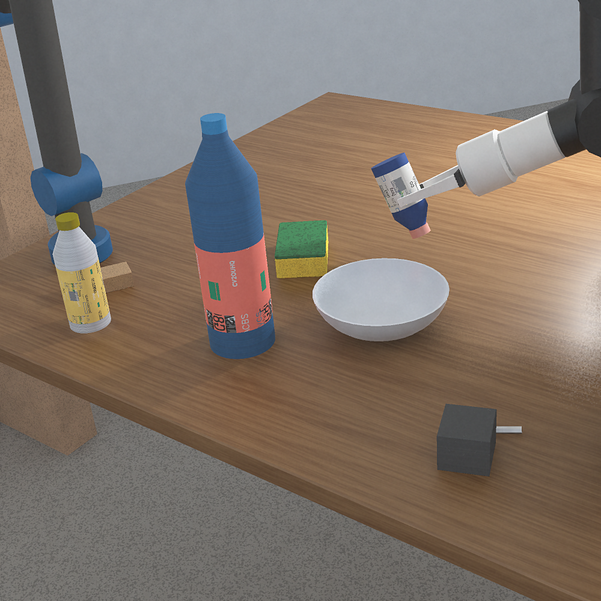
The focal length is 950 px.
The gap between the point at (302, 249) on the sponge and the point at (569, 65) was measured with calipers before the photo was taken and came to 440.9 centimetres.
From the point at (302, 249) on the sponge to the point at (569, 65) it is 440.9 centimetres.
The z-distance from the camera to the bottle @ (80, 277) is 152.5 centimetres.
